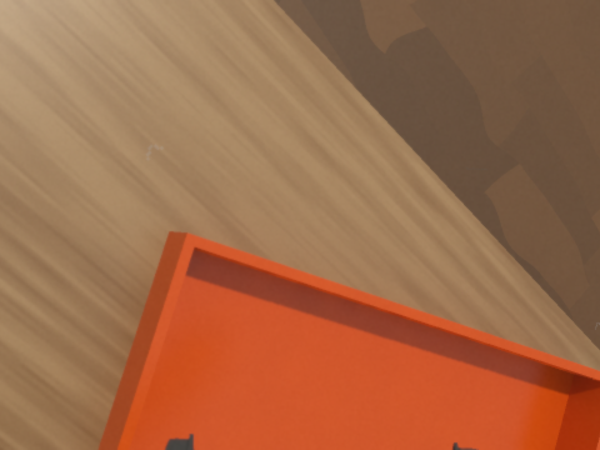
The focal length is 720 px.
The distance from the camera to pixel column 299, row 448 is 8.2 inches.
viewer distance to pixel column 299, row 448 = 8.2 inches
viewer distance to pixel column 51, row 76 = 7.2 inches
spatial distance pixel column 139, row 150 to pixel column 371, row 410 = 4.1 inches
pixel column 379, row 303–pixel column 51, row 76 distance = 4.2 inches
